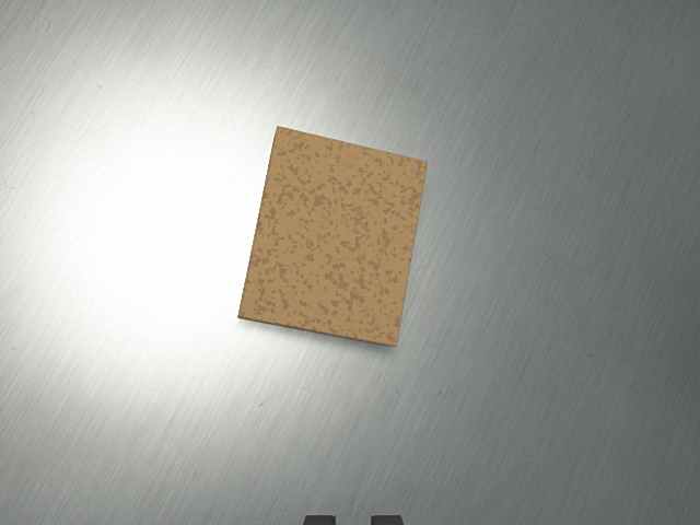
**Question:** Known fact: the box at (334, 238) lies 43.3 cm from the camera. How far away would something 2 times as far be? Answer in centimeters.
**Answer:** 86.6 cm

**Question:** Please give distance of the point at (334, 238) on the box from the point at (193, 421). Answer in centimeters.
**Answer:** 14.7 cm

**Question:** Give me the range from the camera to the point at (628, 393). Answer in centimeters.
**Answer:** 49.2 cm

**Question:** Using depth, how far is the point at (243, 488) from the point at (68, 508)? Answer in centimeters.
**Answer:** 10.6 cm

